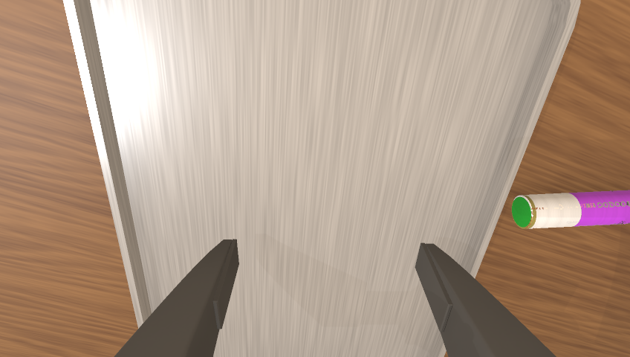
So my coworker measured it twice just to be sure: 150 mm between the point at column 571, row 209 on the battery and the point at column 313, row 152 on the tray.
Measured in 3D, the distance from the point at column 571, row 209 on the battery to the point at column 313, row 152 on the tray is 150 mm.
